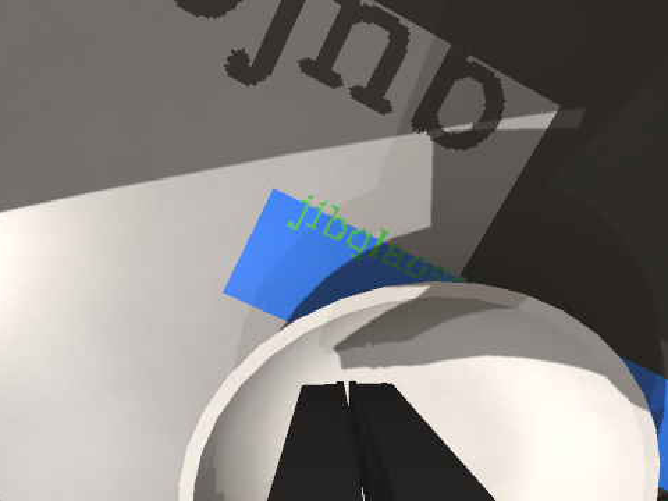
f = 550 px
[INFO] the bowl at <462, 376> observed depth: 128 millimetres.
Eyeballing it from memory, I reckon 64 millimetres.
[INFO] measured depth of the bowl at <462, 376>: 128 millimetres.
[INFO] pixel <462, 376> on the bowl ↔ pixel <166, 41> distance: 96 millimetres.
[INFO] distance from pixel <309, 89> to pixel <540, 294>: 69 millimetres.
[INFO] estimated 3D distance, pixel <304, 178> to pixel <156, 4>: 44 millimetres.
